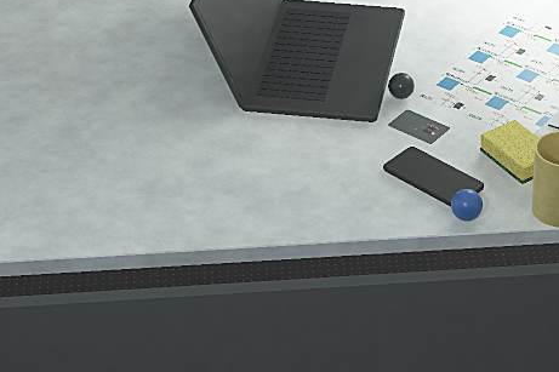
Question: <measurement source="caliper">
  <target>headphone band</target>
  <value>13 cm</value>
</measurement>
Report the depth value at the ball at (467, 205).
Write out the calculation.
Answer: Real size ≈ 4.5 cm
Endpoints: (451, 205), (482, 205)
Apparent size = 482 - 451 = 31 px
Focal length ≈ 1850 px
Depth = focal length · real size / apparent size = 1850 · 4.5 / 31 = 268.5 cm
